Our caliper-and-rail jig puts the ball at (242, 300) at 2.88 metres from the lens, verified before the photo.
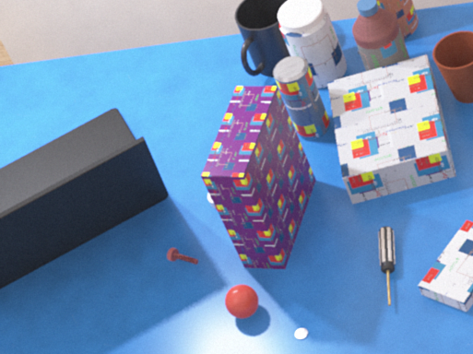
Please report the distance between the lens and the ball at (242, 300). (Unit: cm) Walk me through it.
Depth: about 288.0 cm (given)
No estimate is needed, so the answer is 288.0 cm.
